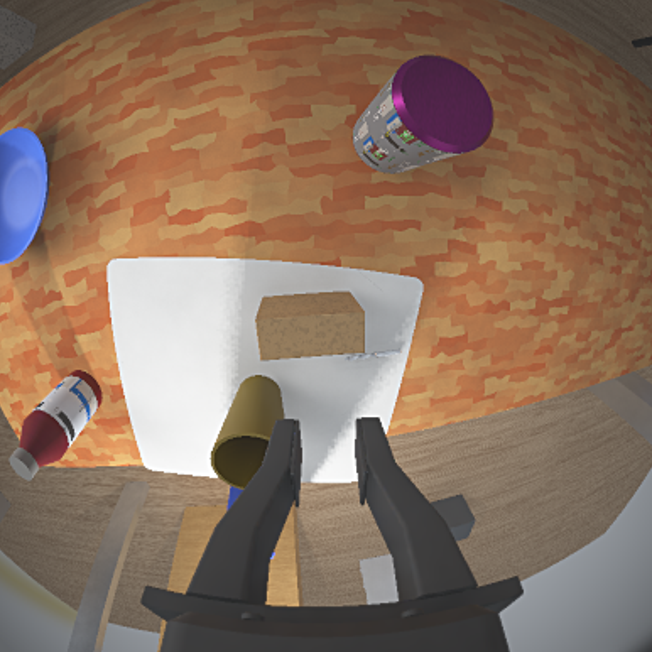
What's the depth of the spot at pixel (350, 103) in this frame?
roughly 23.4 centimetres

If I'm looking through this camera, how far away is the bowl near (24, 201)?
roughly 20.8 centimetres

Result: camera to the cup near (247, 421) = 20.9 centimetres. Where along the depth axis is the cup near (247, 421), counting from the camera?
20.9 centimetres

